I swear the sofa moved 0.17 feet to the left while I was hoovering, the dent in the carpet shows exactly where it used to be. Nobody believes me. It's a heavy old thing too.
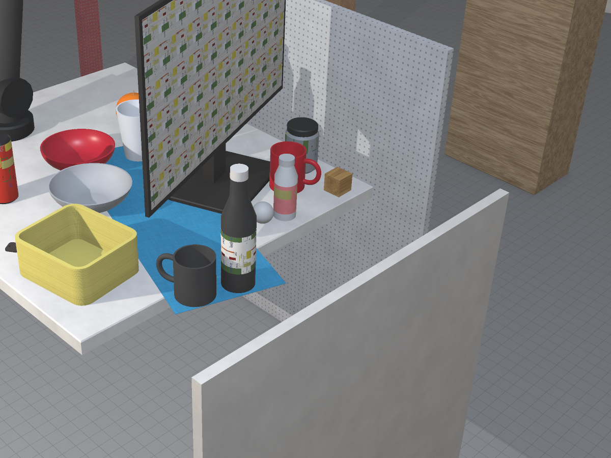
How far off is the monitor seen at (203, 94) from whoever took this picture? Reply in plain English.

Maybe 5.8 feet.

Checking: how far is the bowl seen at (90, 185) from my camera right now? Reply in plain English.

6.3 feet, roughly.

